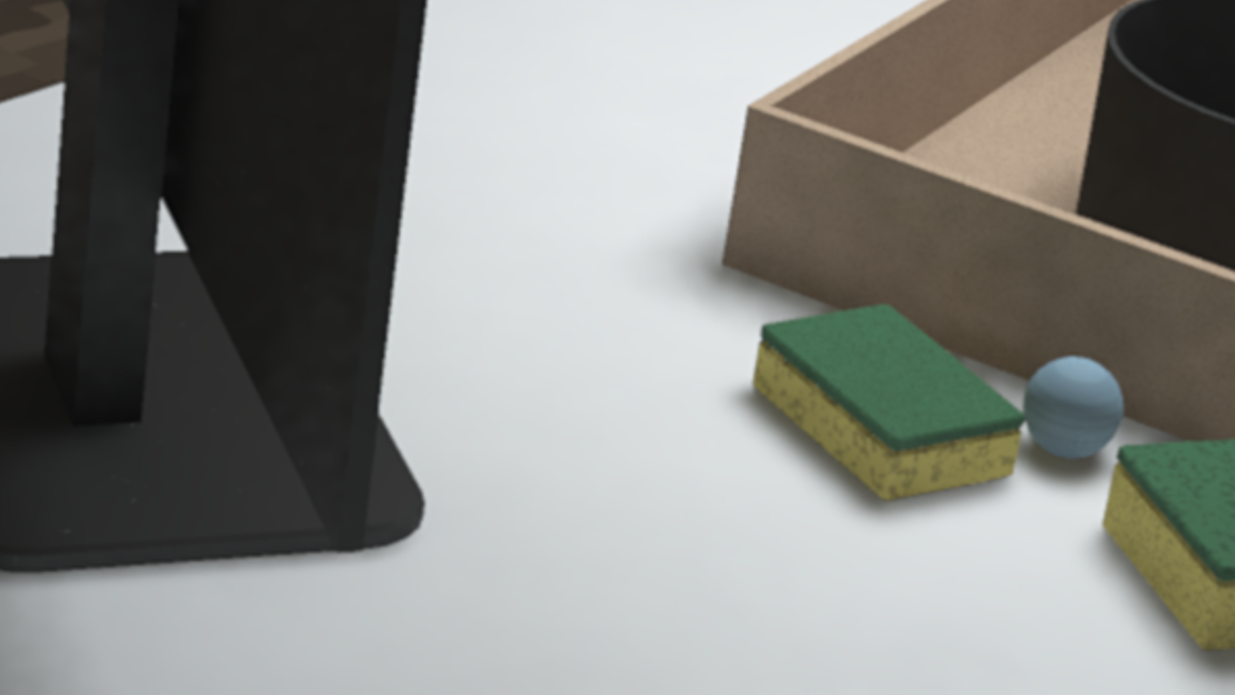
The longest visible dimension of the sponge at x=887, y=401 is 0.11 metres.
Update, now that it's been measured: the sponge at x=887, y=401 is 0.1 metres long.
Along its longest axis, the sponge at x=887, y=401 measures 0.1 metres.
